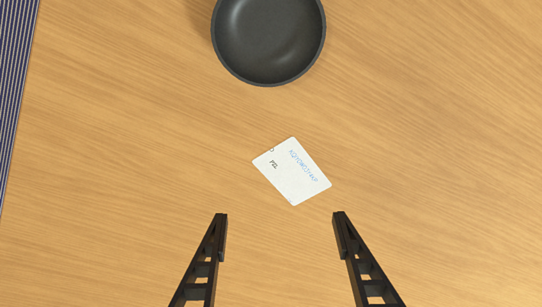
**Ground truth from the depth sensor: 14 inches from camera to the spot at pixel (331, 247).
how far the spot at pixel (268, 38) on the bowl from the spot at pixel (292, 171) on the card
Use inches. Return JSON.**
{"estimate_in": 4.6}

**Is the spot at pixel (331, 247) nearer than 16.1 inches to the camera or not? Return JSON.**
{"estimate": true}

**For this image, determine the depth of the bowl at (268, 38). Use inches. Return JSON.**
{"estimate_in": 8.6}

